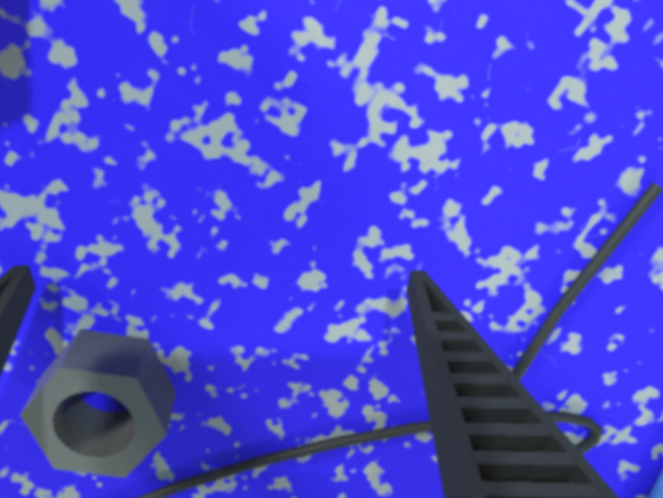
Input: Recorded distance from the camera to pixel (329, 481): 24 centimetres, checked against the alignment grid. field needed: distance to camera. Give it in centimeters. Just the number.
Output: 24
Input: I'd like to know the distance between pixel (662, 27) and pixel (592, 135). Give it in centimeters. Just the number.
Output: 3.5
